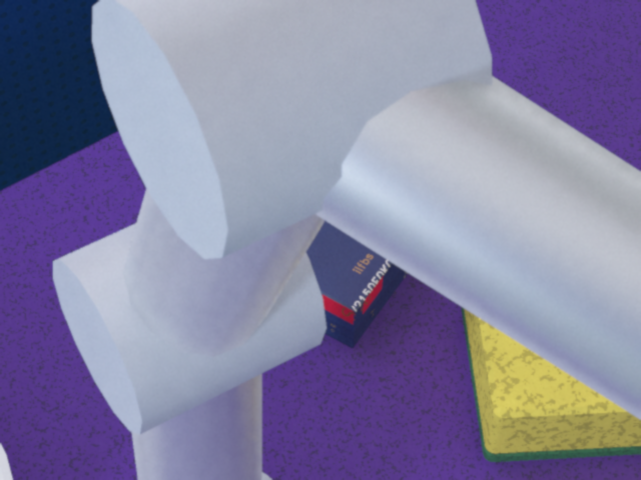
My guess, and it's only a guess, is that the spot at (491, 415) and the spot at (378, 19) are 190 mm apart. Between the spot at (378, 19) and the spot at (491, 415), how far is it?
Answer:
About 340 mm.
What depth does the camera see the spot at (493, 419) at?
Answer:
604 mm, roughly.
